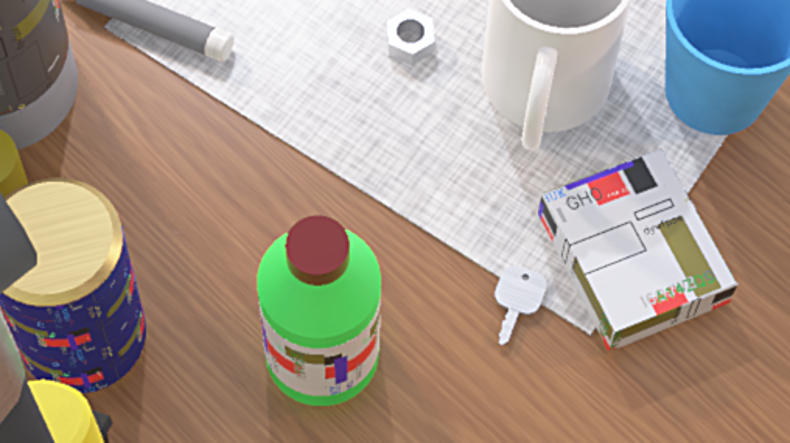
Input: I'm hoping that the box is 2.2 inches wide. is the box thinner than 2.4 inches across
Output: Nope
